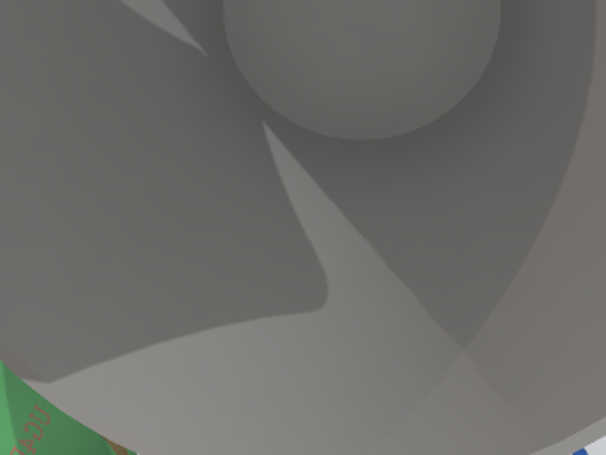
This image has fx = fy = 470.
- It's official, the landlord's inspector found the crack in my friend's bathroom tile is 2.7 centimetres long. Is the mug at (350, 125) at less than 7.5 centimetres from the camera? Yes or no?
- No
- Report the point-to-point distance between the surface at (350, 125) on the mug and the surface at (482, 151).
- 3.8 centimetres
